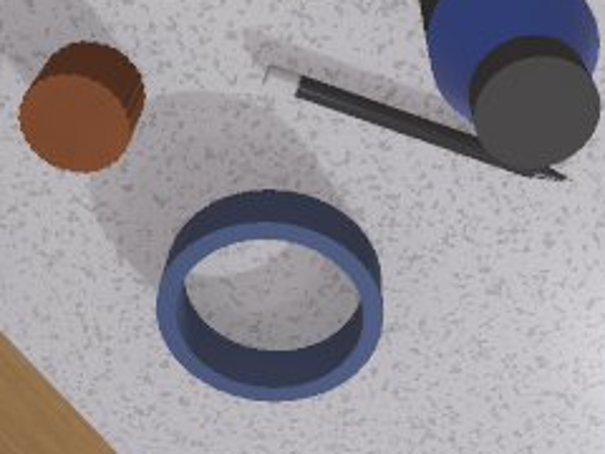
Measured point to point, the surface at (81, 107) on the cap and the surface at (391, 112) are 112mm apart.
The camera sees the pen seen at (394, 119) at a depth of 352mm.
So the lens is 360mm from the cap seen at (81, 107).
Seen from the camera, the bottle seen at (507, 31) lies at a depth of 254mm.
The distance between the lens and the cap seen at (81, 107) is 360mm.
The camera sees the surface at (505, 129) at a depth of 248mm.
